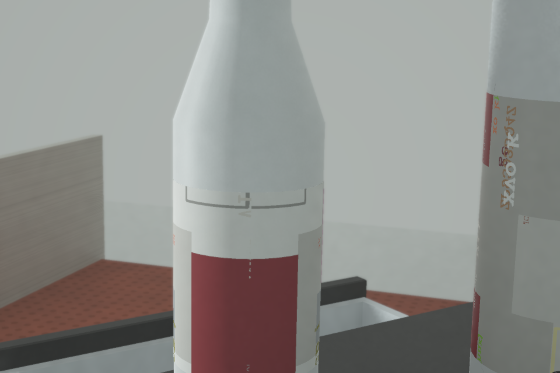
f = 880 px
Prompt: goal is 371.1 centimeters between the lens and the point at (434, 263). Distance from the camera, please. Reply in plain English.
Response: It's roughly 444.9 centimeters from the lens.

